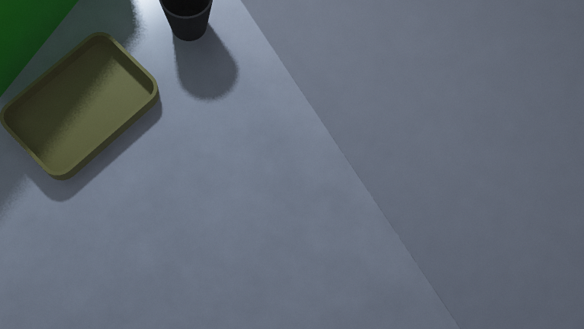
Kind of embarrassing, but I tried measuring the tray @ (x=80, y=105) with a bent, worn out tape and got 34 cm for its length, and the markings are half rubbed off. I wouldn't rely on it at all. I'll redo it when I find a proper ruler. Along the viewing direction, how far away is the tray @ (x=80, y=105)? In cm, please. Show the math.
Actual size ~ 19.5 cm
Endpoints: (26, 151), (134, 57)
Size in pixels = sqrt((134 - 26)**2 + (151 - 57)**2) = 143 px
Focal length ~ 620 px
Distance = focal length * actual size / size in pixels = 620 * 19.5 / 143 = 84.5 cm
